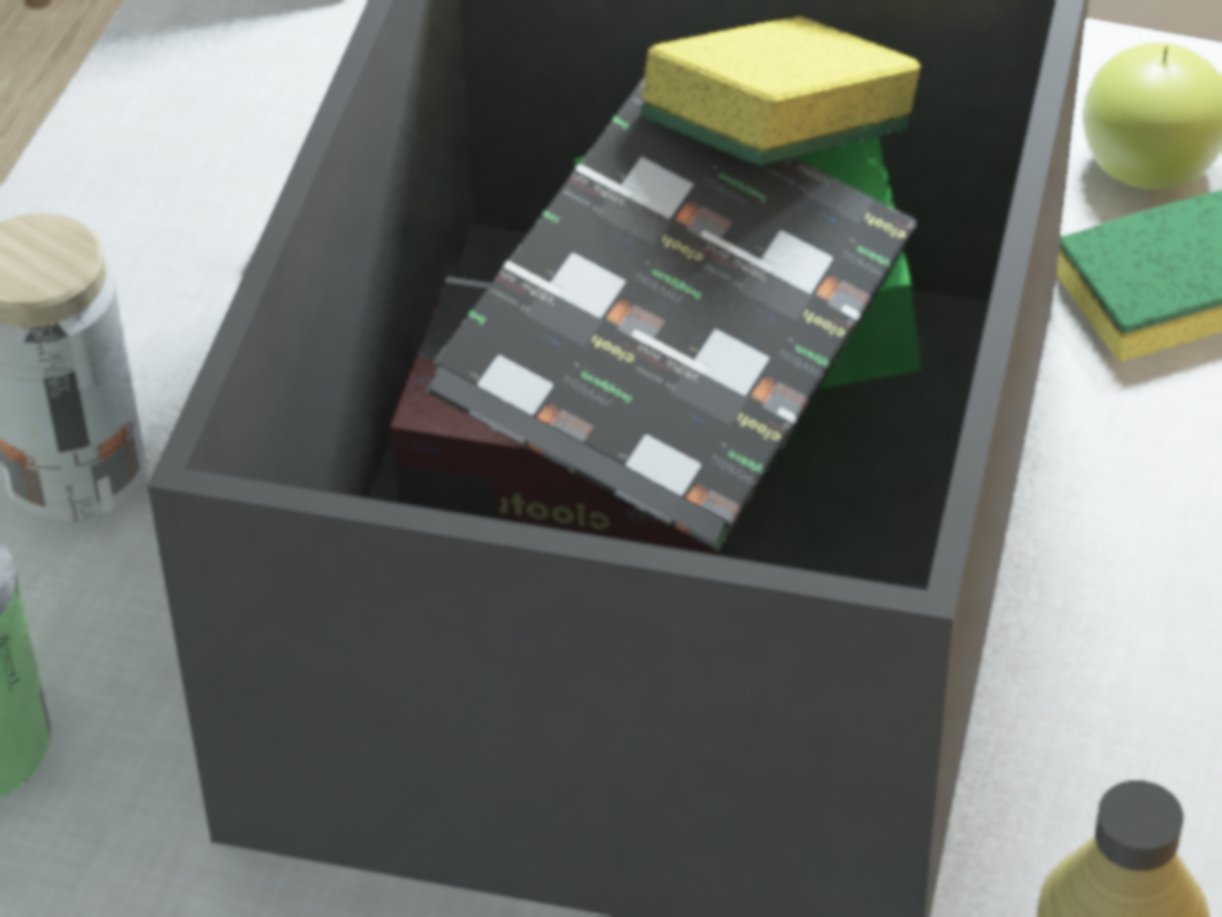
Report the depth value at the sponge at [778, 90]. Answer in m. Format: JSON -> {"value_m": 1.32}
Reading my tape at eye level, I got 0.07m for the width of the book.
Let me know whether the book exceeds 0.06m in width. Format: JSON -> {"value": true}
